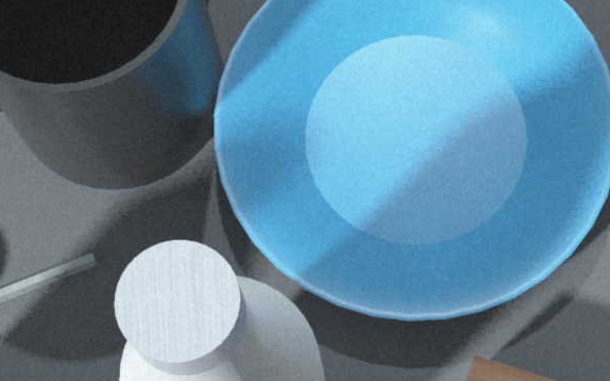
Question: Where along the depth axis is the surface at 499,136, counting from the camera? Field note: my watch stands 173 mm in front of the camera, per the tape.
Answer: ~609 mm

